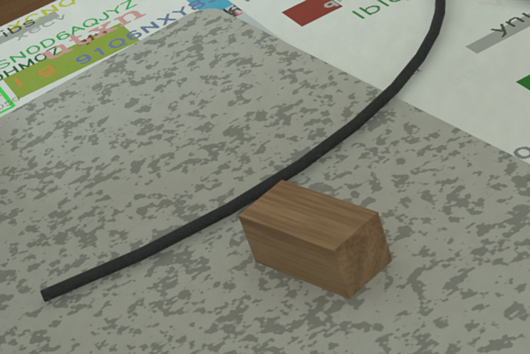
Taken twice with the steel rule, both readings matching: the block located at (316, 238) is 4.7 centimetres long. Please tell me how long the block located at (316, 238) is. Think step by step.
Physical size ≈ 4.7 cm (your figure)
Answer: 4.7 cm
